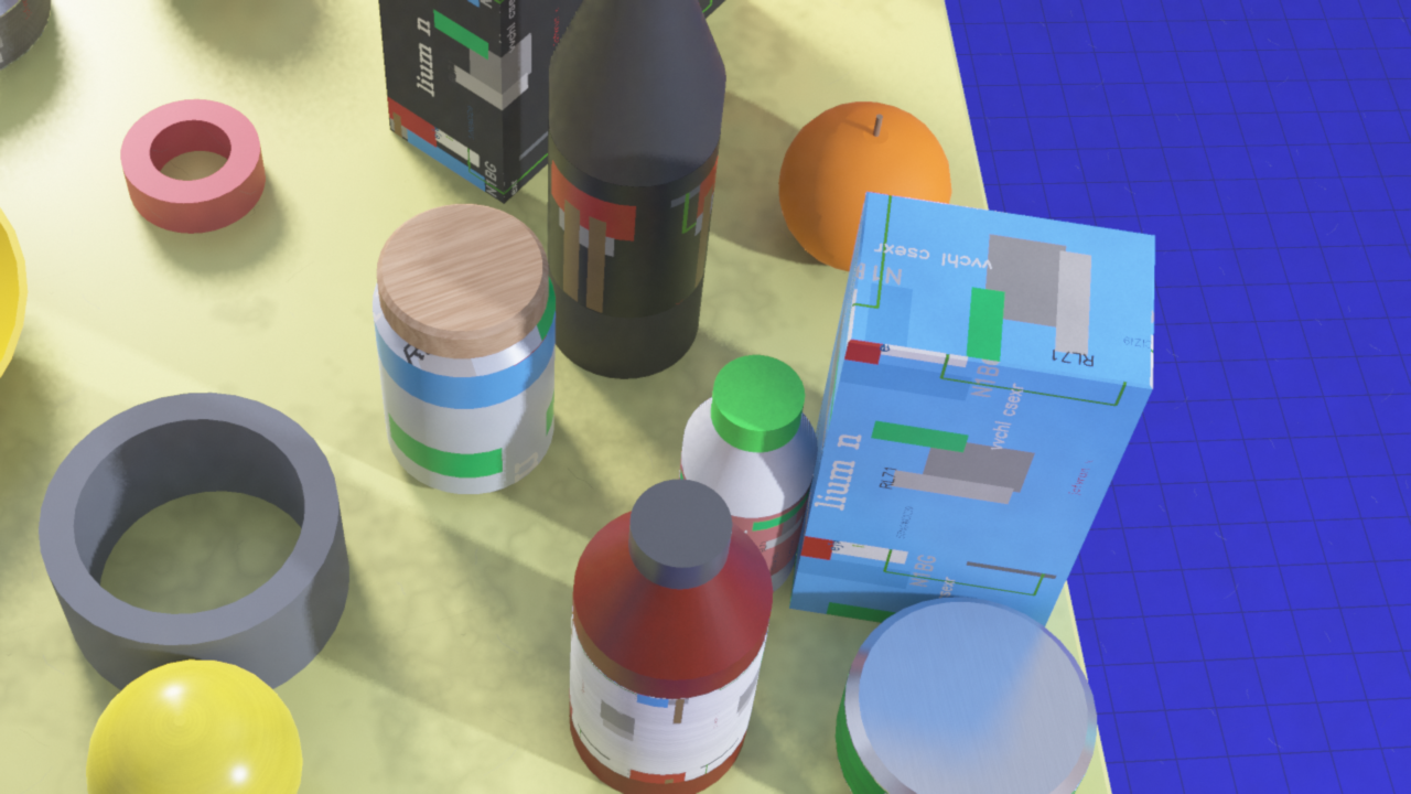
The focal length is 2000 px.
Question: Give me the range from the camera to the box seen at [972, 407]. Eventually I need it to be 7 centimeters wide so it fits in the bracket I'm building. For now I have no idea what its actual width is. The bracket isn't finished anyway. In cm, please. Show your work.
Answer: Physical span: about 9.4 cm
Edge pixels: (823, 398), (1126, 446)
Apparent span = sqrt((1126 - 823)^2 + (446 - 398)^2) = 307 px
Depth = focal length * physical span / apparent span = 2000 * 9.4 / 307 = 61.2 cm
